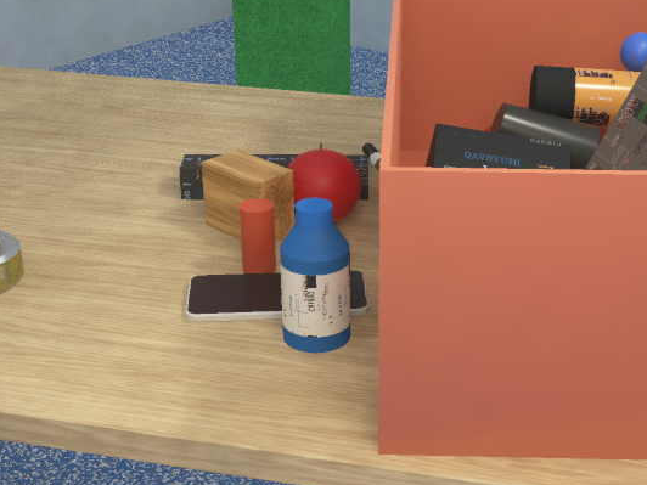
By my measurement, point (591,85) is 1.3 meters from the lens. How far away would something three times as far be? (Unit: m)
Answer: 3.9 meters
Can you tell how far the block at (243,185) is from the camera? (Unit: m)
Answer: 1.228 meters
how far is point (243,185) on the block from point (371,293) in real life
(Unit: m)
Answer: 0.182 meters
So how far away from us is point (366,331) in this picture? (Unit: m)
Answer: 1.087 meters
